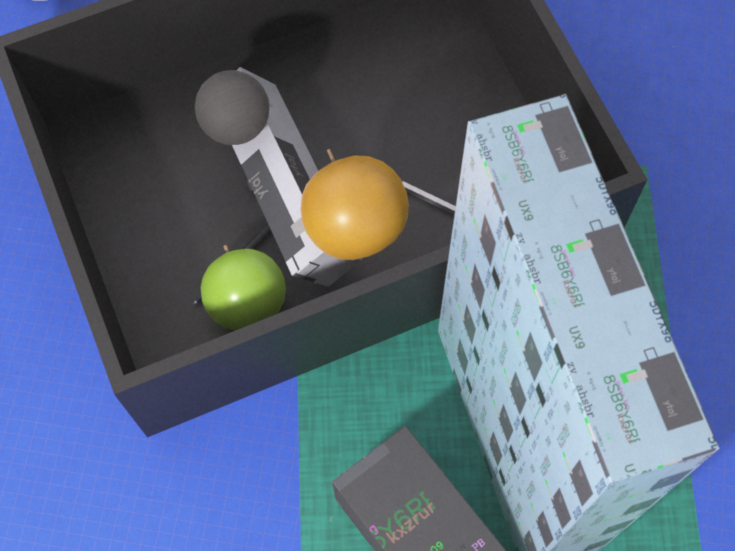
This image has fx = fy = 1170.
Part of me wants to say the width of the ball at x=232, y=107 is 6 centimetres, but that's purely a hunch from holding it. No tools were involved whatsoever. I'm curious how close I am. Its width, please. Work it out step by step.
Distance from the camera ≈ 88.1 cm
Edge pixels: (205, 81), (258, 134)
Apparent size = sqrt((258 - 205)^2 + (134 - 81)^2) = 75 px
True size = distance from the camera * apparent size / focal length = 88.1 * 75 / 1170 = 5.6 cm
